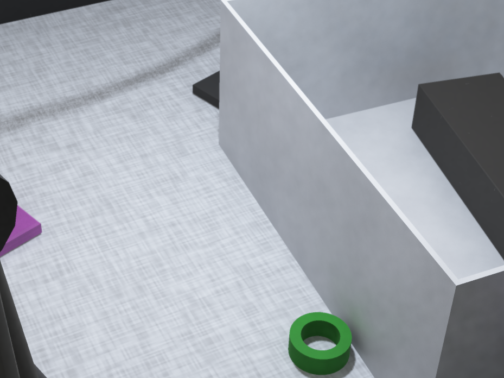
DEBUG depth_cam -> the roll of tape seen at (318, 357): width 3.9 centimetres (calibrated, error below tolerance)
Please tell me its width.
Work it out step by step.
True span = 3.9 cm (given)
There's nothing to calculate: the width is 3.9 cm.
